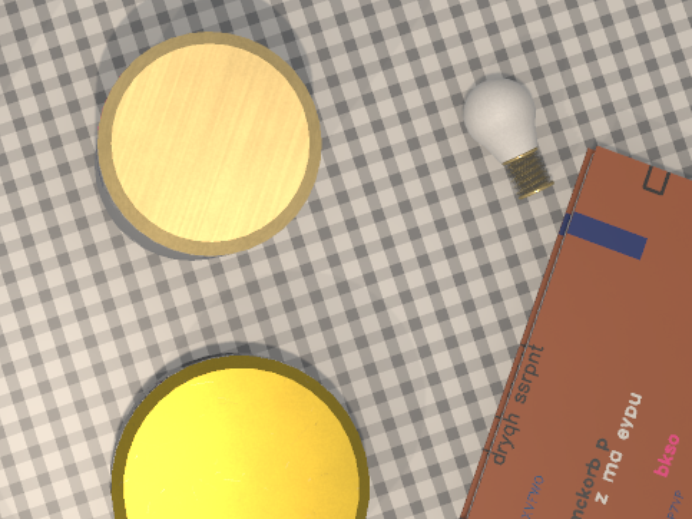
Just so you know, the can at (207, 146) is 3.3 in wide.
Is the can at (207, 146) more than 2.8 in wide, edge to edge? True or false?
True.
